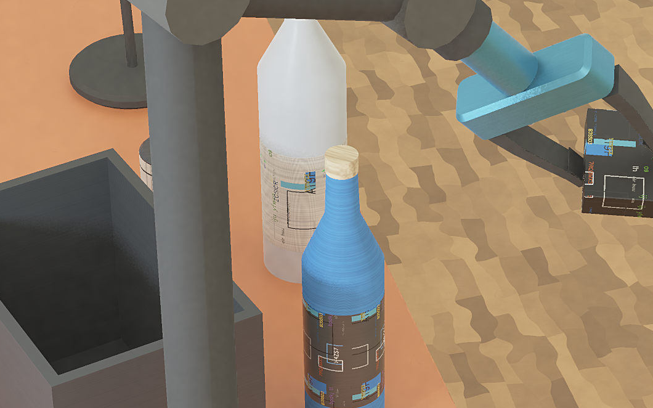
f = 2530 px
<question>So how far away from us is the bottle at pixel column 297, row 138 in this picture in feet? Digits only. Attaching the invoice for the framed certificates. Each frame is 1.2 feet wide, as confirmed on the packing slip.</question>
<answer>8.2</answer>
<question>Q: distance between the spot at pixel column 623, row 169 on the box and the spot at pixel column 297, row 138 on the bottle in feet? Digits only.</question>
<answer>1.5</answer>
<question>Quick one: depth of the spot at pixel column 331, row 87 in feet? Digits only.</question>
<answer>8.1</answer>
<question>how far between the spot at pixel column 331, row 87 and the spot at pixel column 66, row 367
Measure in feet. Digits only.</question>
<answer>1.2</answer>
